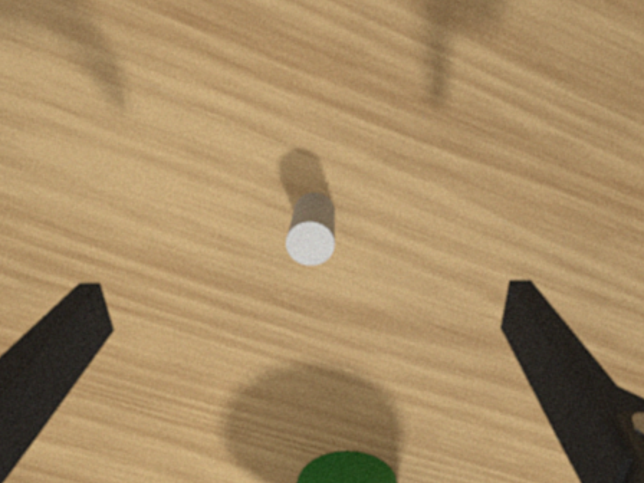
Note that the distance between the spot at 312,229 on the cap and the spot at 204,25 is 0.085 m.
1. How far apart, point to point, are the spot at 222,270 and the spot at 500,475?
approx. 0.204 m
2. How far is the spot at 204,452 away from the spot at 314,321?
approx. 0.111 m
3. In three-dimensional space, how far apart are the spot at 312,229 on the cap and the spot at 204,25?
0.085 m
